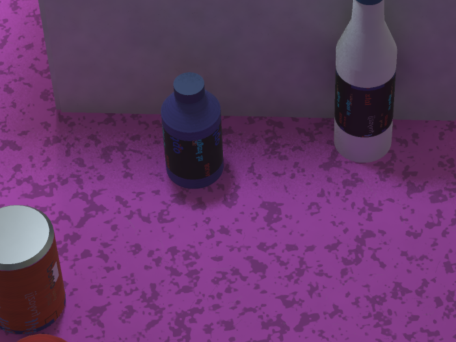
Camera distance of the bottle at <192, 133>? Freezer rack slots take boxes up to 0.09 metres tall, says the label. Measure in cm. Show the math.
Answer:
Actual size: about 5.7 cm
Endpoints: (163, 132), (221, 128)
Apparent size = sqrt((221 - 163)^2 + (132 - 128)^2) = 58 px
Focal length: about 1610 px
Distance from the camera = focal length * actual size / apparent size = 1610 * 5.7 / 58 = 158.2 cm
